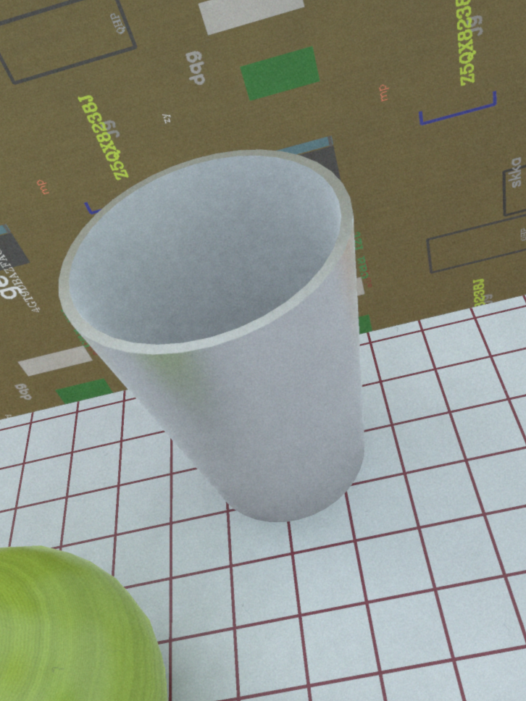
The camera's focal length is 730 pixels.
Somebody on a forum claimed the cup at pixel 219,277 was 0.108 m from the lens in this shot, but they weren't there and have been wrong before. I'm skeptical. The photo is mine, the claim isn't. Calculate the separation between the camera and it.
0.244 m
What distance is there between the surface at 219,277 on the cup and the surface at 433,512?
0.103 m
